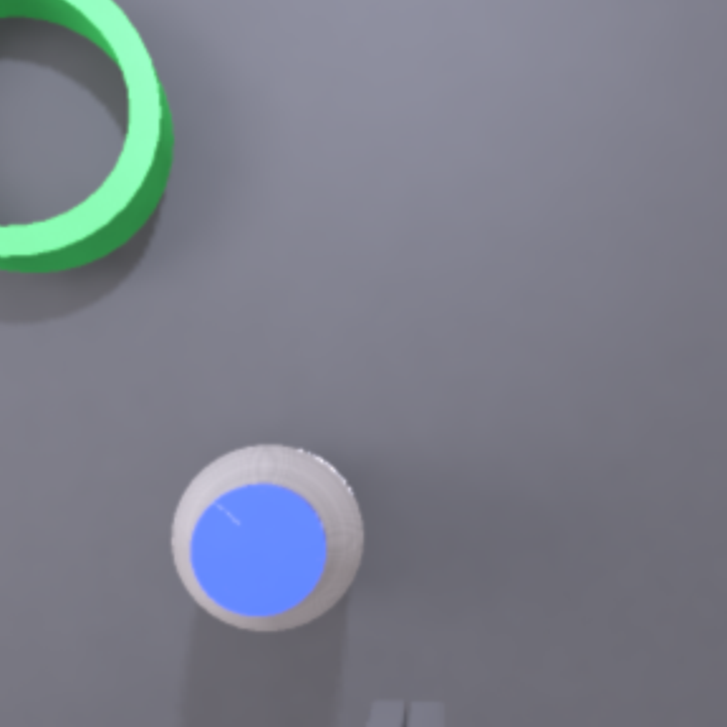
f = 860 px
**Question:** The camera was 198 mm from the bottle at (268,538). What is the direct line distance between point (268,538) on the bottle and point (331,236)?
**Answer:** I get 148 mm.

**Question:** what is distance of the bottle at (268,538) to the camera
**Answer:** The camera is 198 mm from the bottle at (268,538).

